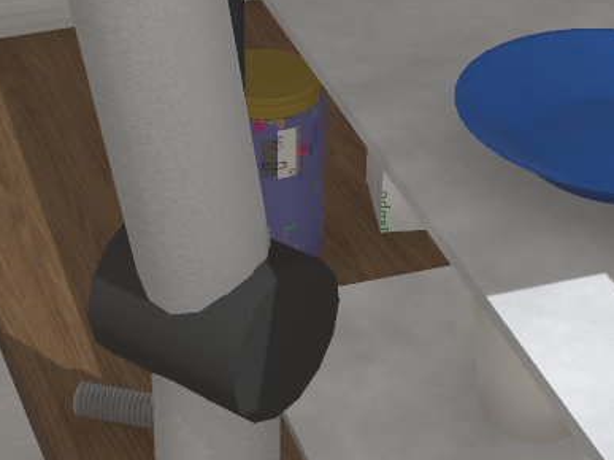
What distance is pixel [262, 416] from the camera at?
roughly 27.8in
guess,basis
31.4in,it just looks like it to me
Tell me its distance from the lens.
roughly 27.8in
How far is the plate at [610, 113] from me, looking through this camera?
roughly 27.7in
